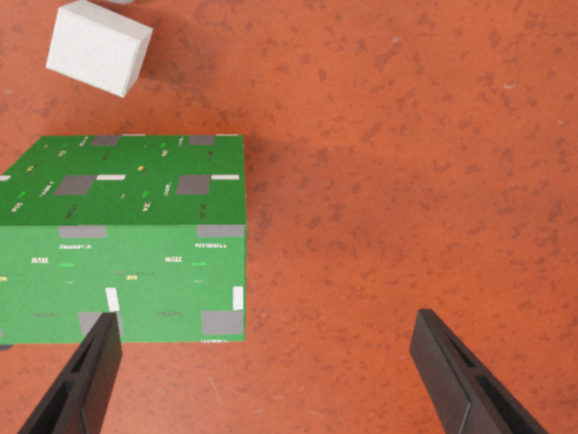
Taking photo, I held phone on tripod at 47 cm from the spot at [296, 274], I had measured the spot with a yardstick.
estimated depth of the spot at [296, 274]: 47 cm
